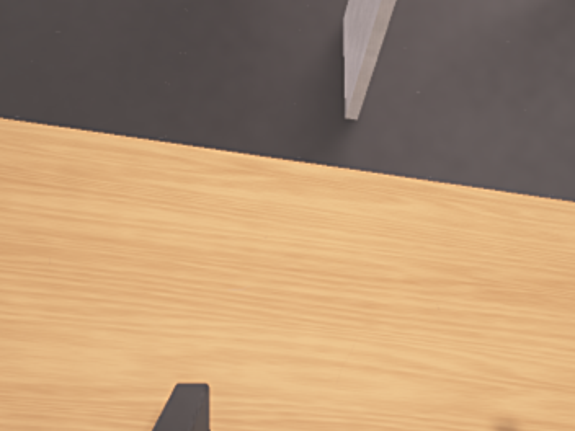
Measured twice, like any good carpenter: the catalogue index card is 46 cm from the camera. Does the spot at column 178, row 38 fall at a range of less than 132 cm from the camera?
no
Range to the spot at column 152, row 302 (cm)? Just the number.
21.2
